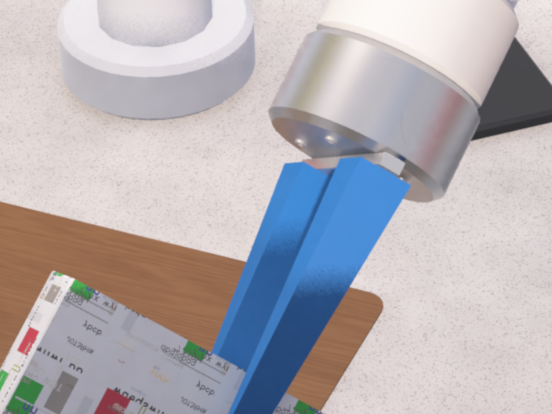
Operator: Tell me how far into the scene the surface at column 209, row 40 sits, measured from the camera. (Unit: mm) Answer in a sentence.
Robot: The surface at column 209, row 40 sits 1449 mm from the camera.
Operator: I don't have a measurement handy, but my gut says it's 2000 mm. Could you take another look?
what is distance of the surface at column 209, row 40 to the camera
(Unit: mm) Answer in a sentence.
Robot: Seen from the camera, the surface at column 209, row 40 lies at a depth of 1449 mm.
